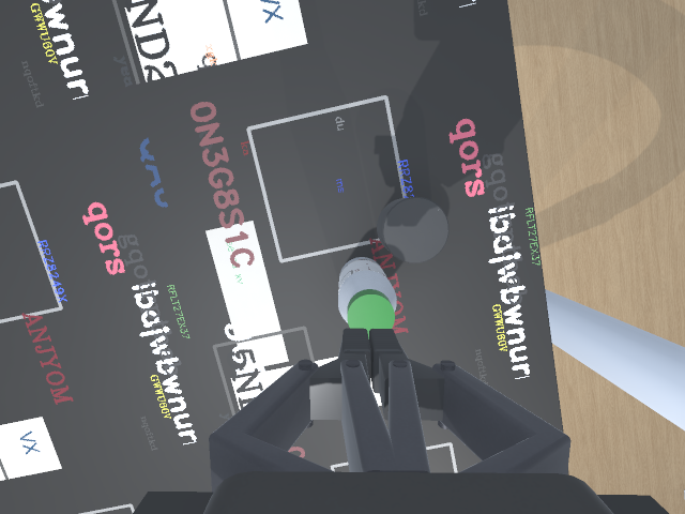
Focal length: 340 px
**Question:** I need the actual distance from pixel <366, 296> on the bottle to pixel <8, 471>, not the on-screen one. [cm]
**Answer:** 44cm

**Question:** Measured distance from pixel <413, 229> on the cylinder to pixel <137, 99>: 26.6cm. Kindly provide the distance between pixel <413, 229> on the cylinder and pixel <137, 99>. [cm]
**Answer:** 26.6cm

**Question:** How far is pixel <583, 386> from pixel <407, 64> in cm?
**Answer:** 148.8cm

